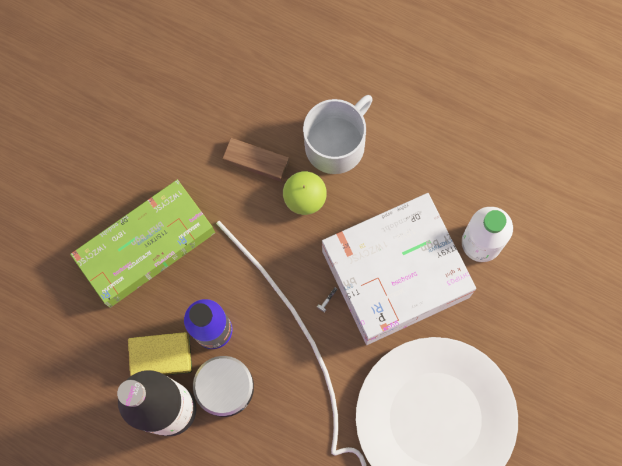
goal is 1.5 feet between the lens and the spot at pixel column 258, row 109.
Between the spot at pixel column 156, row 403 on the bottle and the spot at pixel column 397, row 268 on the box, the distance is 1.3 feet.
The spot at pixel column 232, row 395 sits 4.8 feet from the camera.
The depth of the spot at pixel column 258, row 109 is 5.2 feet.
